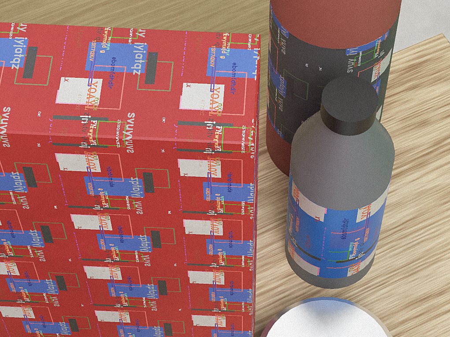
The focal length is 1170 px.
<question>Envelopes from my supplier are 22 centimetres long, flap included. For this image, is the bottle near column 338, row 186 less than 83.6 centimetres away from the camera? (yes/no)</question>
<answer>Yes.</answer>
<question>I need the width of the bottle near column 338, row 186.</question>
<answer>Roughly 5.7 centimetres.</answer>
